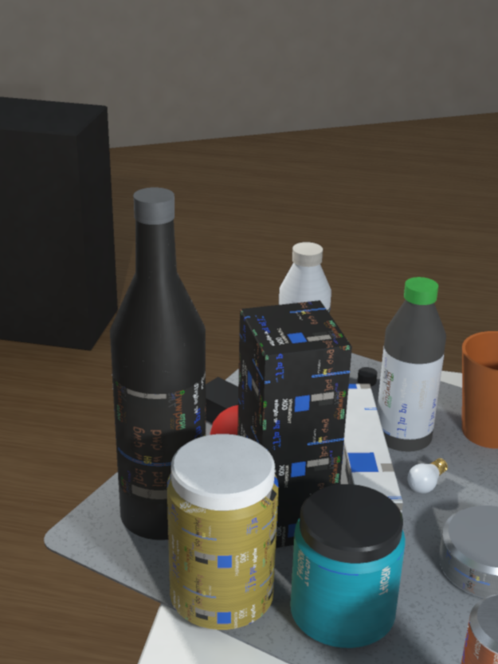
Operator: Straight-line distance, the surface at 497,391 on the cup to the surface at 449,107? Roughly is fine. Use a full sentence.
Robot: The distance from the surface at 497,391 on the cup to the surface at 449,107 is 3.14 m.
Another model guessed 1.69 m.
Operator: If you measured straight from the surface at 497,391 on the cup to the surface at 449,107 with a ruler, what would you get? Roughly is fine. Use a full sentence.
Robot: A string stretched from the surface at 497,391 on the cup to the surface at 449,107 would measure 3.14 m.
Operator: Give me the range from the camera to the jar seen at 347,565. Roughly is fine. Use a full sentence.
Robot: The z-distance from the camera to the jar seen at 347,565 is 0.72 m.
